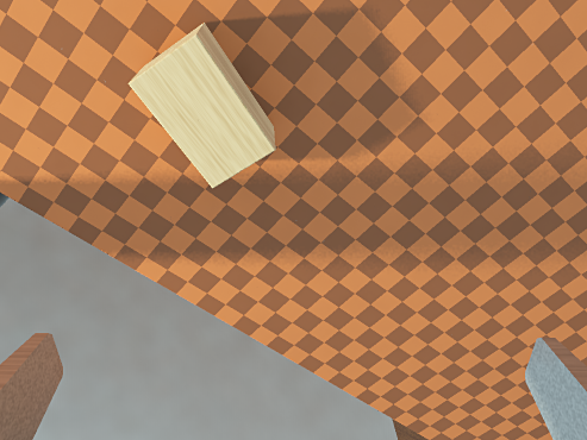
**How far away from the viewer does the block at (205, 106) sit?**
26.5 cm

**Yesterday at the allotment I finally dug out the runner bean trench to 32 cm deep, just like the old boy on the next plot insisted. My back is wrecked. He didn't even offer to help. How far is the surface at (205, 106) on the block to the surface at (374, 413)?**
110 cm

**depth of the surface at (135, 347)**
78.3 cm

